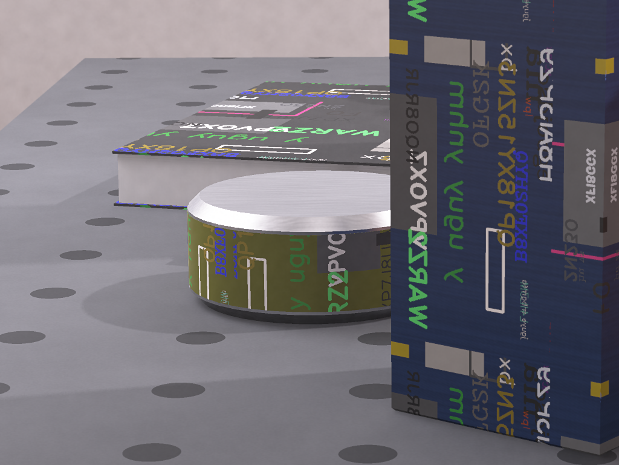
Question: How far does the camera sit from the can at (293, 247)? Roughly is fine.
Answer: Approximately 70 cm.

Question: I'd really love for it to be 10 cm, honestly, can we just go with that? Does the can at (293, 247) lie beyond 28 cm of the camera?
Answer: Yes.

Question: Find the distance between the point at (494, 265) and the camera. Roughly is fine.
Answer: It's roughly 58 cm from the lens.

